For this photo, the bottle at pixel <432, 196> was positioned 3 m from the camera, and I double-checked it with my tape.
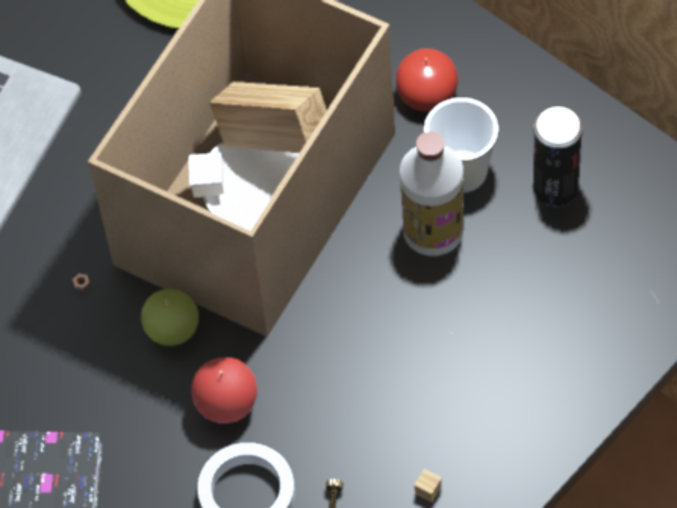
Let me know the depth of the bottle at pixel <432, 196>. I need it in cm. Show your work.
Distance ≈ 300.0 cm (given)
There's nothing to calculate: the depth is 300.0 cm.
